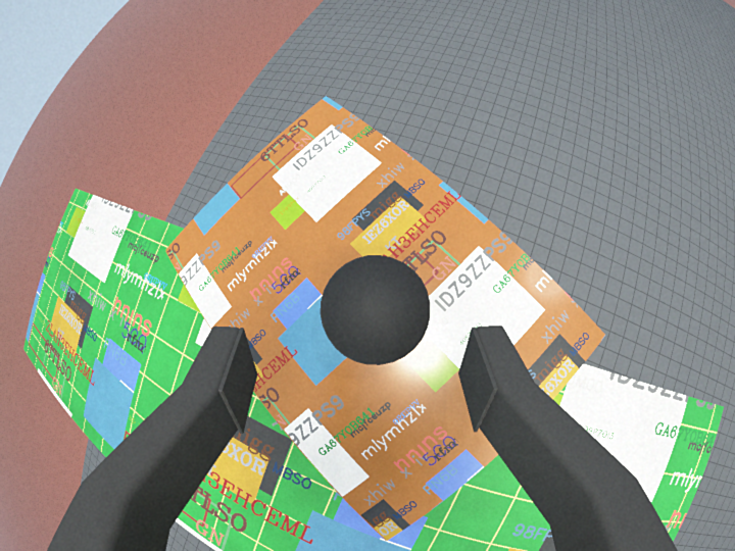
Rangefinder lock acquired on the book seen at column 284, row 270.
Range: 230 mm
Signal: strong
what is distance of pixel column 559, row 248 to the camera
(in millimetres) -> 235
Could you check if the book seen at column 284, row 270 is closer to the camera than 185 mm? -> No.
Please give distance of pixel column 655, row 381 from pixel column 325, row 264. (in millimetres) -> 275
